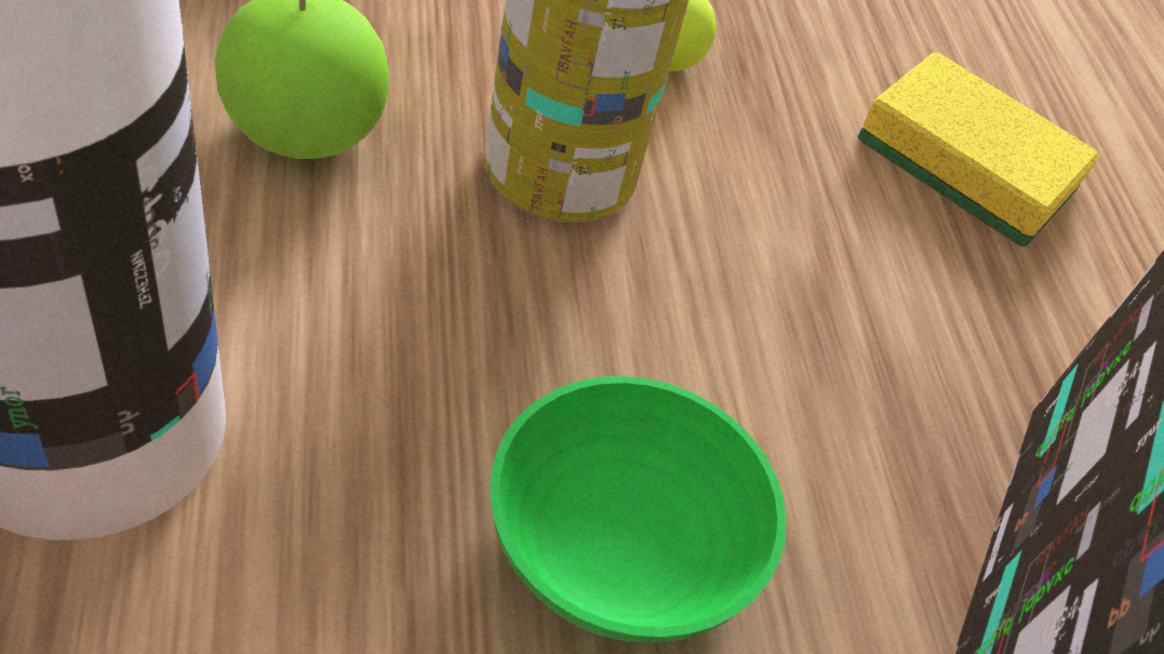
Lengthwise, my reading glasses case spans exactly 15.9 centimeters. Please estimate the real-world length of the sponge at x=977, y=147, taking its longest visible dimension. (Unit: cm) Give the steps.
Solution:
Depth ~ 53.2 cm
Edge pixels: (890, 87), (1064, 202)
Size in the image = sqrt((1064 - 890)**2 + (202 - 87)**2) = 209 px
Focal length ~ 1170 px
True size = depth * size in the image / focal length = 53.2 * 209 / 1170 = 9.5 cm
